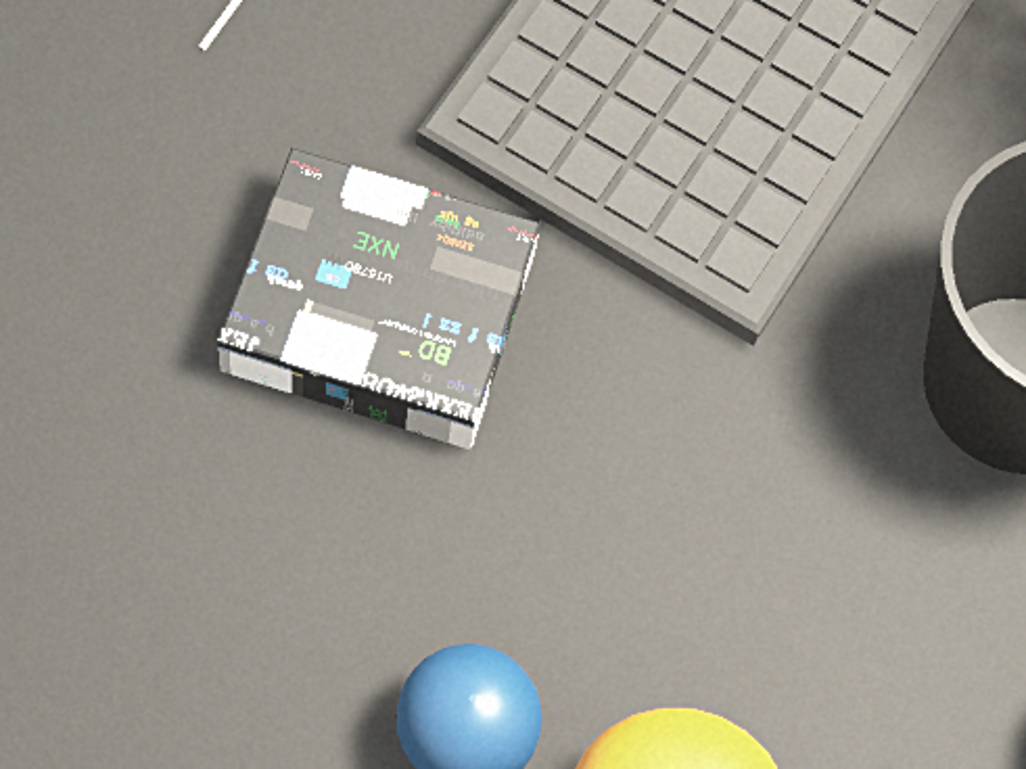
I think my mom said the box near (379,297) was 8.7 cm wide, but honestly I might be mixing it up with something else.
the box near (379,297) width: 8.5 cm.
